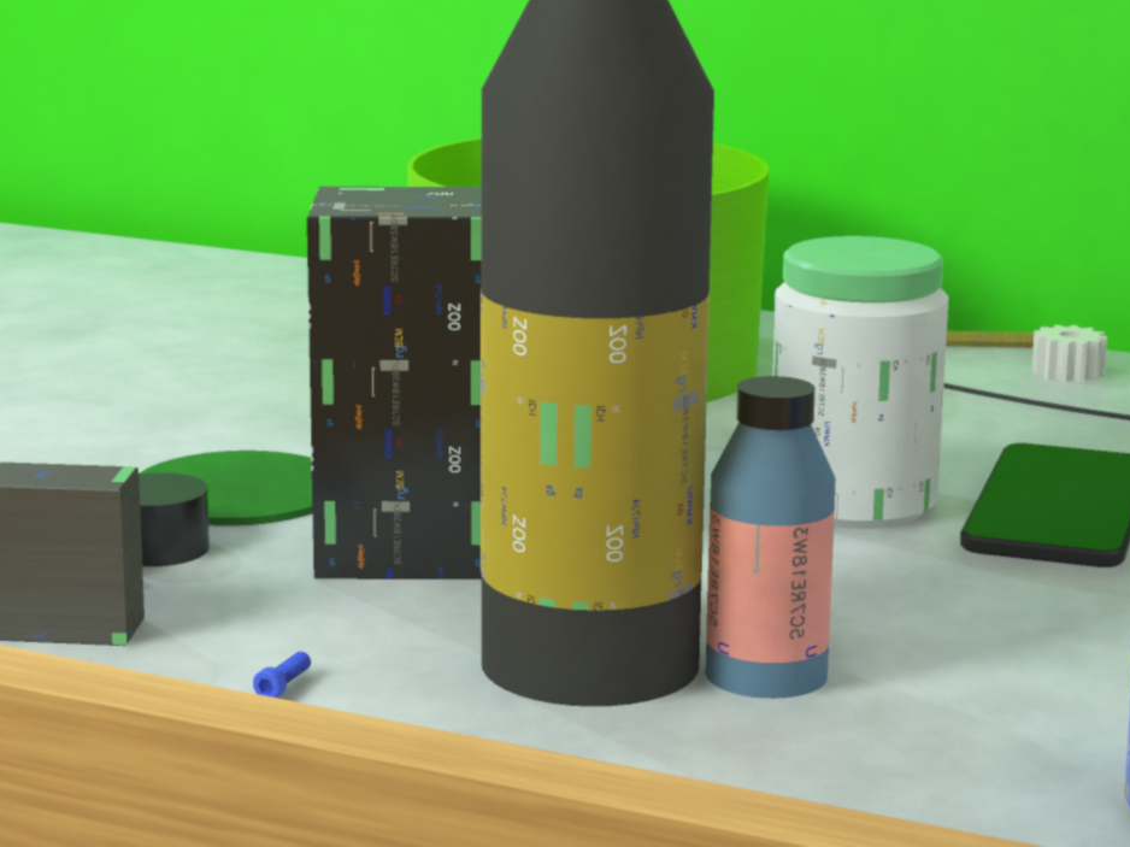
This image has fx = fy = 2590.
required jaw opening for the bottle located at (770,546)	0.047 m
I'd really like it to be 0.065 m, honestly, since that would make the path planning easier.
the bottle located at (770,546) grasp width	0.047 m
